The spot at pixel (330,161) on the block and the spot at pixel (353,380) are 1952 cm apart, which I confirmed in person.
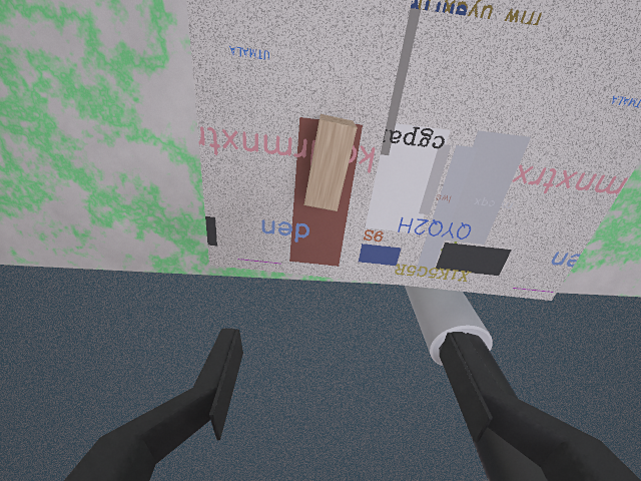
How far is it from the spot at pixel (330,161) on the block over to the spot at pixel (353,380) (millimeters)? I think there's been a mix-up: it looks like 1952 mm, not 1952 cm.
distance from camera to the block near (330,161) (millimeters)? 270 mm
